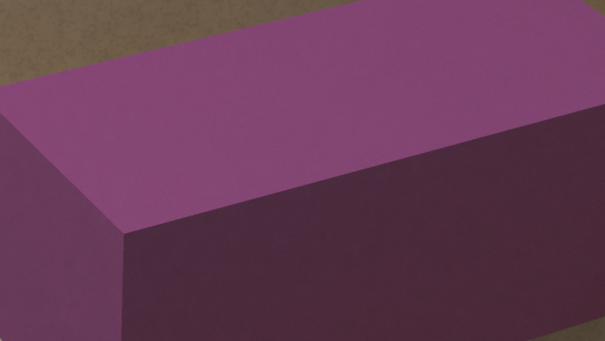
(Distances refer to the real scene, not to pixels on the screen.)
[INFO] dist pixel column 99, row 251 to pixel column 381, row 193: 4 centimetres
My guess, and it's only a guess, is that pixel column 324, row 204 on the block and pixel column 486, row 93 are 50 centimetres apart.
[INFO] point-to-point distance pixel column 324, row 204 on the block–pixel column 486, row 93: 4 centimetres
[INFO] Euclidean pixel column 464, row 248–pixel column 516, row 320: 2 centimetres
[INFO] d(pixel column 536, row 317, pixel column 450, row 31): 5 centimetres
